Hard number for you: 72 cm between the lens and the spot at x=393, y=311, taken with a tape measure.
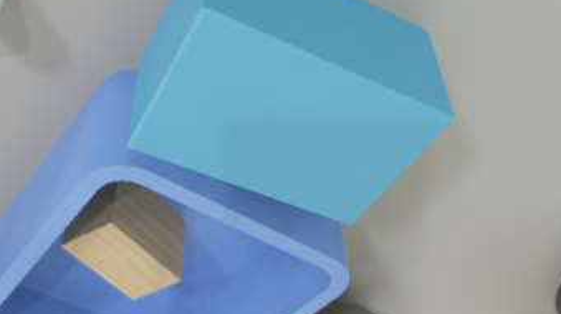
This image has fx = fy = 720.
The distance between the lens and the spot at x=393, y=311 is 72 cm.
